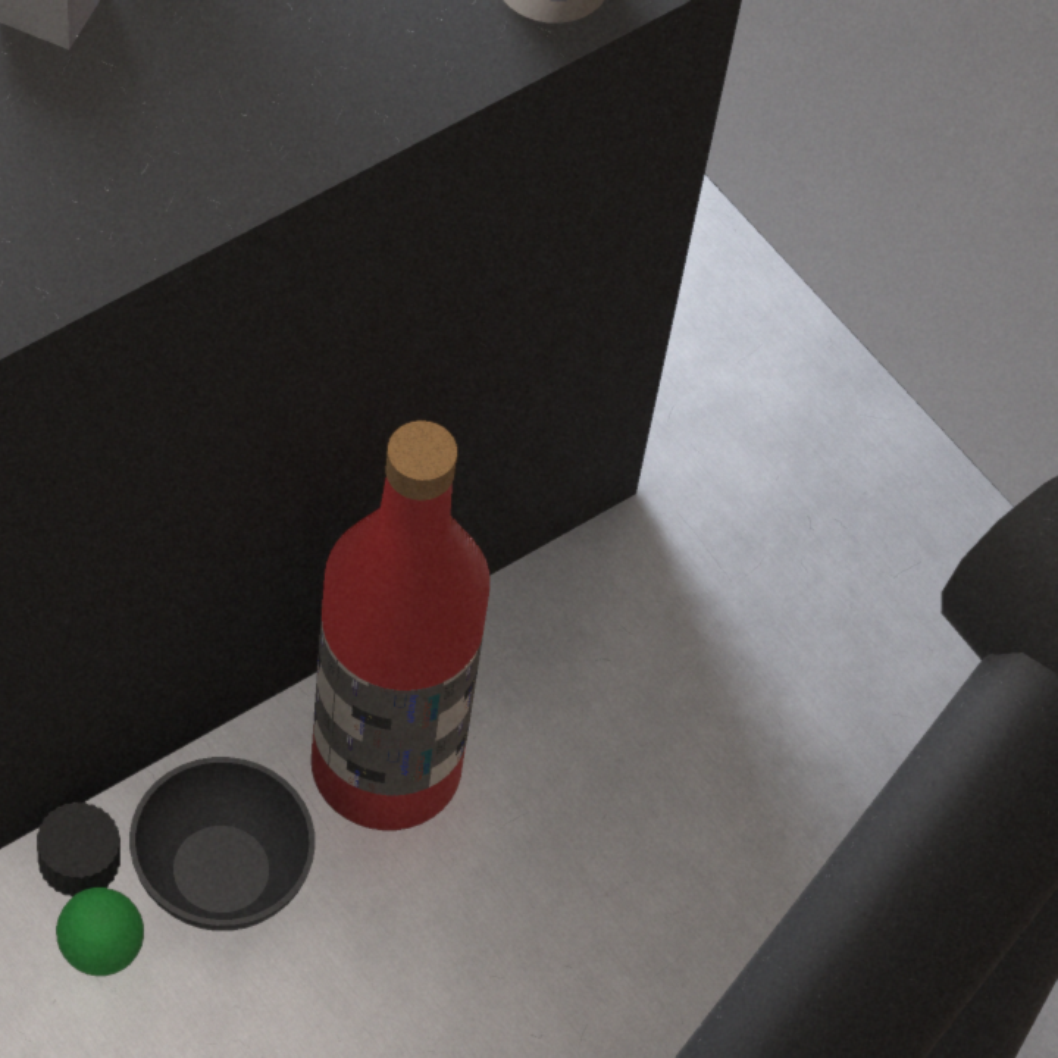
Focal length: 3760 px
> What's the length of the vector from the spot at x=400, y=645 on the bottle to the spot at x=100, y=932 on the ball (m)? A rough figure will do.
0.2
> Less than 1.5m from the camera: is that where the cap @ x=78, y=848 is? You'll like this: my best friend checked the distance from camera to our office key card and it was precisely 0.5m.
No
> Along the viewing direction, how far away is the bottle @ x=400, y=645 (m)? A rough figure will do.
1.7
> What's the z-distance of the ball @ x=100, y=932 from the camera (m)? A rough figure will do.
1.8
